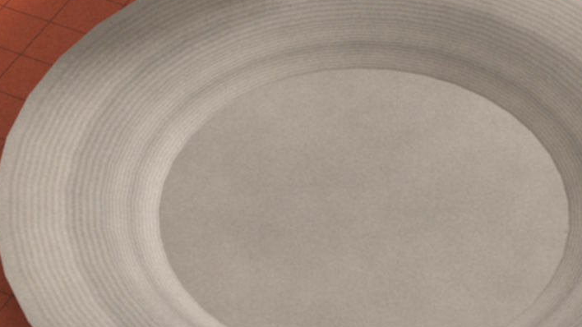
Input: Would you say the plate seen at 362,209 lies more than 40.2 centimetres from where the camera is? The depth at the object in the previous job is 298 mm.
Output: yes
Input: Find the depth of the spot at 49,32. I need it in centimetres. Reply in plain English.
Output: About 56.3 centimetres.
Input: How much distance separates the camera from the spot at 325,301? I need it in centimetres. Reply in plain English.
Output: Maybe 48.4 centimetres.
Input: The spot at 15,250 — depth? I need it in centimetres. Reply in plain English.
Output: I'd estimate 48.3 centimetres.
